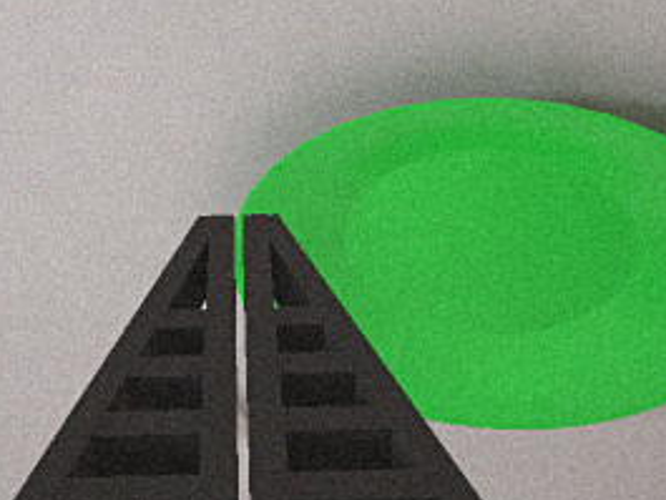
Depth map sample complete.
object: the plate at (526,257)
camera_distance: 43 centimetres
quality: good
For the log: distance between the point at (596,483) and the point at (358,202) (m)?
Approximately 0.276 m
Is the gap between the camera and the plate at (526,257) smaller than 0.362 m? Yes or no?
No
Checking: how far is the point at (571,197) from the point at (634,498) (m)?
Approximately 0.274 m
